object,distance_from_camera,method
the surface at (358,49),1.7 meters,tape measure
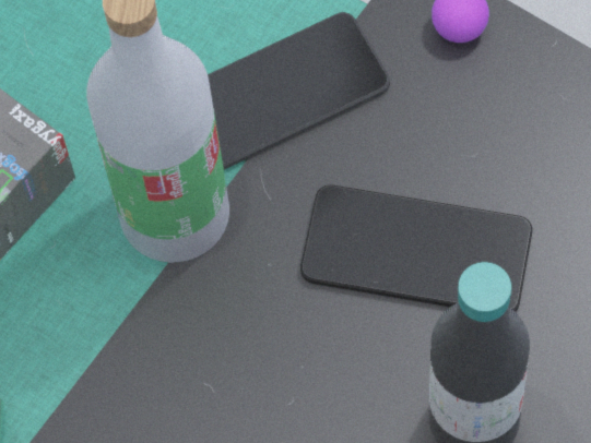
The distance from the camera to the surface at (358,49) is 1.7 meters.
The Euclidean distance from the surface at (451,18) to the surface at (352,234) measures 0.17 meters.
